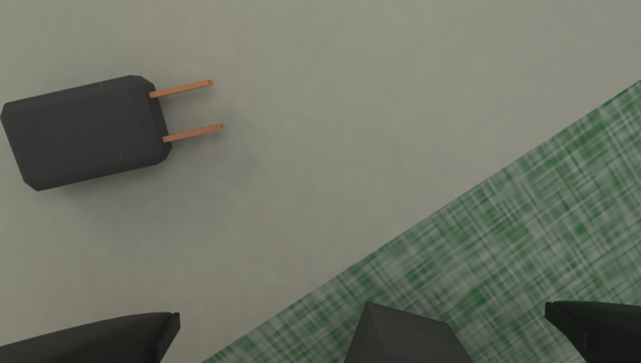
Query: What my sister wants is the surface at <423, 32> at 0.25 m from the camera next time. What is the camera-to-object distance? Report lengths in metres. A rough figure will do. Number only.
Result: 0.14
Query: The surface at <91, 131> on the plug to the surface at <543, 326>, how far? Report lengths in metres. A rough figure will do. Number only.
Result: 0.16
